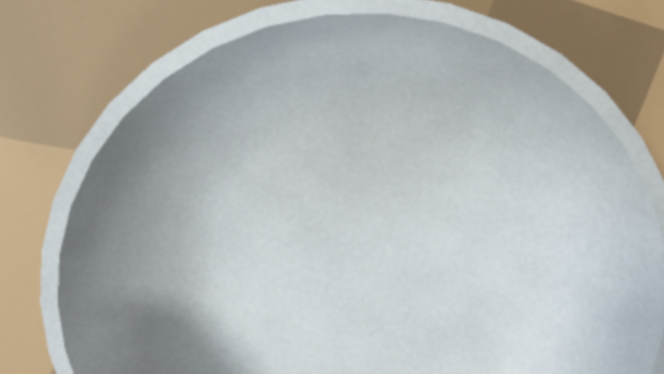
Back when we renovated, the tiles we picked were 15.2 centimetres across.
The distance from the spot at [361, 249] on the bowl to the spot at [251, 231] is 2.2 centimetres.
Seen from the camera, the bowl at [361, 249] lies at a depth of 15.7 centimetres.
